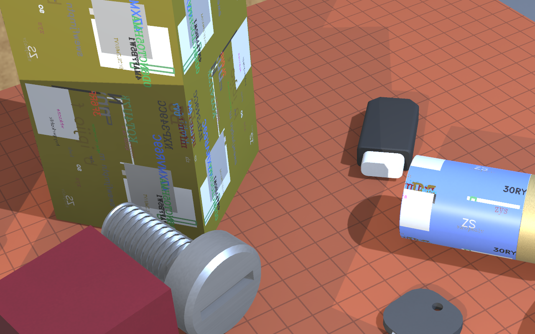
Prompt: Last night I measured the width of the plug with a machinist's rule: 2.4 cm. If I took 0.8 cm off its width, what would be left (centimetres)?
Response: 1.6 cm

